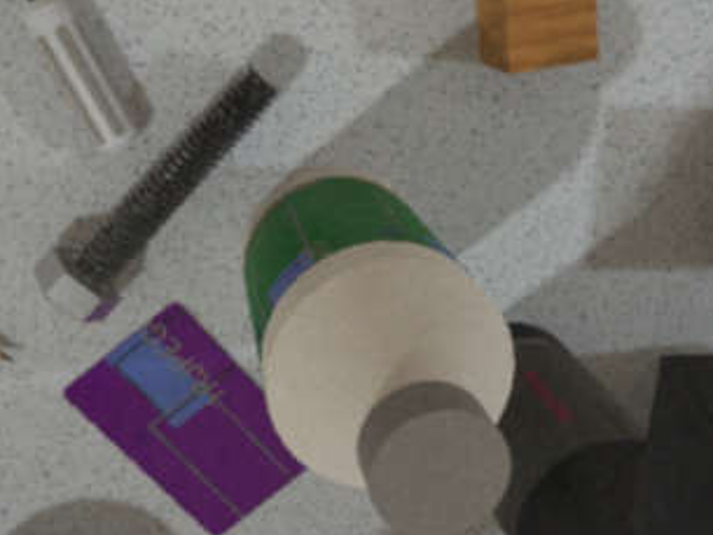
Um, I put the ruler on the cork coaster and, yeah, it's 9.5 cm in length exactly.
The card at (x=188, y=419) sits 32.4 cm from the camera.
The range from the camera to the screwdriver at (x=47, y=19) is 25.7 cm.
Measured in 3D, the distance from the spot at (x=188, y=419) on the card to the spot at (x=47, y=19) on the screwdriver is 14.9 cm.
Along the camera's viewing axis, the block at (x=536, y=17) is 26.9 cm out.
